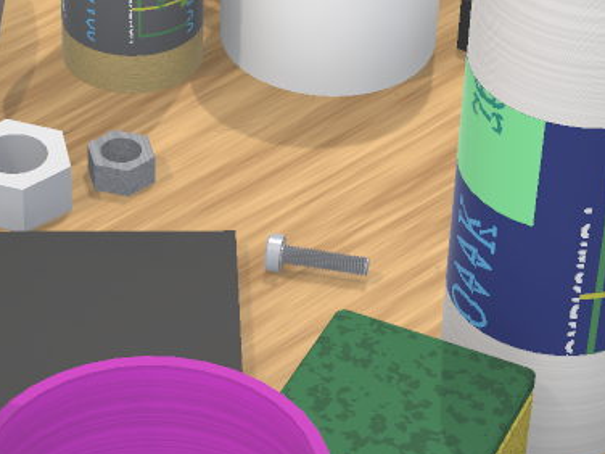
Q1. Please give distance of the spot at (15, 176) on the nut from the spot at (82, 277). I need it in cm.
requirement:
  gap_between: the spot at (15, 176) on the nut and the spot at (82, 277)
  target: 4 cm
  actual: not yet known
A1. 4.3

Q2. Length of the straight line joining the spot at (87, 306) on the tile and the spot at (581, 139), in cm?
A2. 17.4

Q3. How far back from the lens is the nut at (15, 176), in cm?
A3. 75.2

